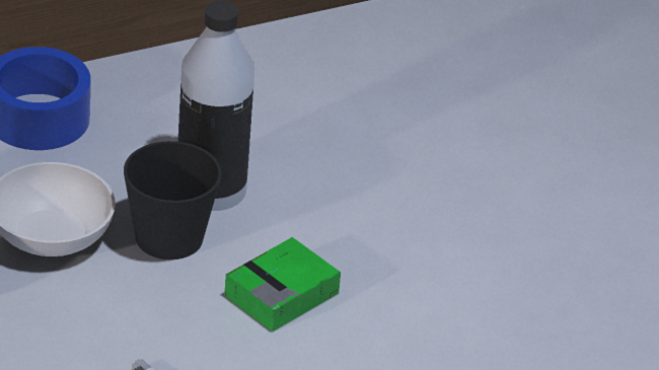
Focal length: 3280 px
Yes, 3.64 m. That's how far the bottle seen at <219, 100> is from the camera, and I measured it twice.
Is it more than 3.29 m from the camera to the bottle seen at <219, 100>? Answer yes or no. yes
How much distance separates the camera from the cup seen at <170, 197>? 3.71 m
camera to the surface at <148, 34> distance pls 5.54 m
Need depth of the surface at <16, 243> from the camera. 3.62 m
